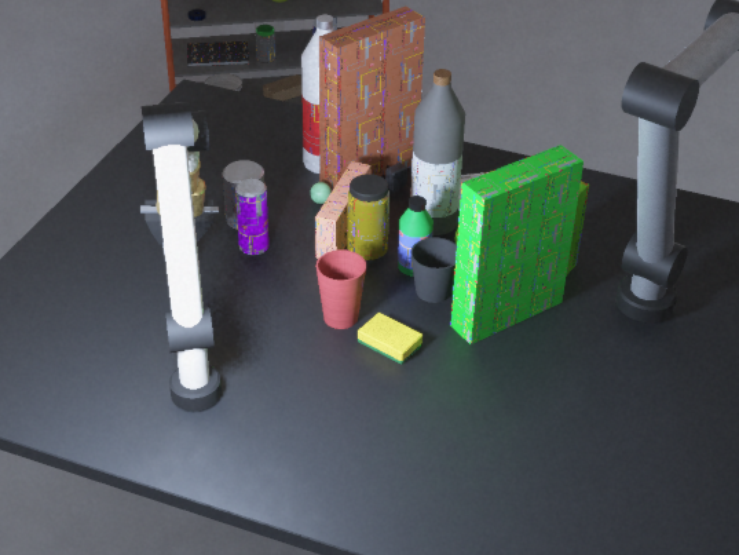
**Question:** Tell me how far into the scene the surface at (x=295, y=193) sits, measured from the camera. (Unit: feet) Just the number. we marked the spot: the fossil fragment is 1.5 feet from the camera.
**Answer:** 7.4

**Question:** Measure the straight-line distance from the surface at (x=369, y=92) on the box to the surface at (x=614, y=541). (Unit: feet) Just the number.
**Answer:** 3.1

